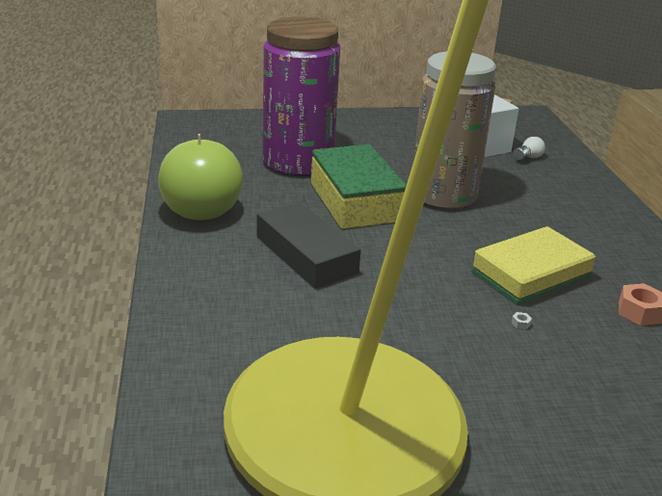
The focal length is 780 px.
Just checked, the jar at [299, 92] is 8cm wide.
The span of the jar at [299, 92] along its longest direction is 17cm.
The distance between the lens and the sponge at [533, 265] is 69cm.
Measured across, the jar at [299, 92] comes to 8cm.
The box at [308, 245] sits 71cm from the camera.
